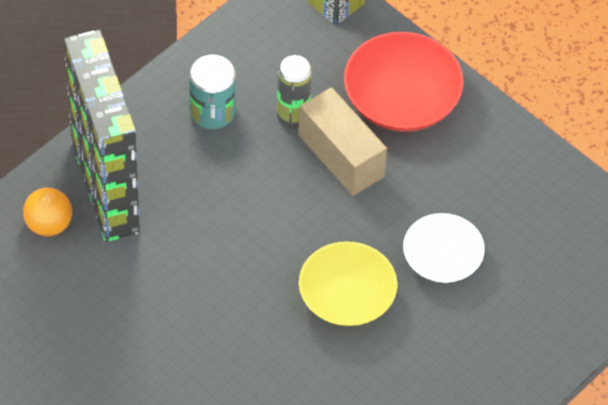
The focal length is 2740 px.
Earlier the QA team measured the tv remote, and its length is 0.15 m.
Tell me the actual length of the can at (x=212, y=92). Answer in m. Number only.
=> 0.12
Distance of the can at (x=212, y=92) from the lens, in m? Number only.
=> 4.36
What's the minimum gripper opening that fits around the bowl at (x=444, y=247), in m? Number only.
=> 0.12
